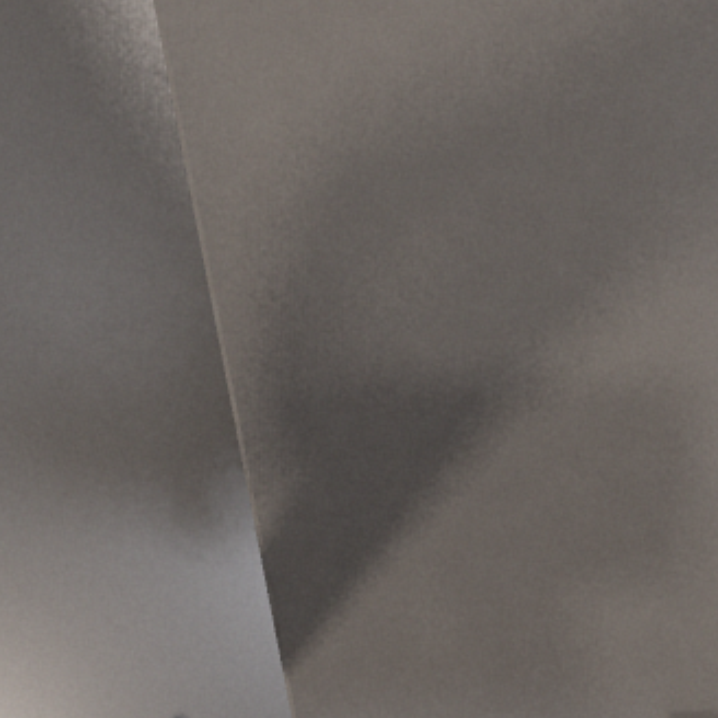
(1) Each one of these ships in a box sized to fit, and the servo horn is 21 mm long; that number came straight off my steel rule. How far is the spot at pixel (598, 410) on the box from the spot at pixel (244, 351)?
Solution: 48 mm.
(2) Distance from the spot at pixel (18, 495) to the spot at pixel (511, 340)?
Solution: 104 mm.
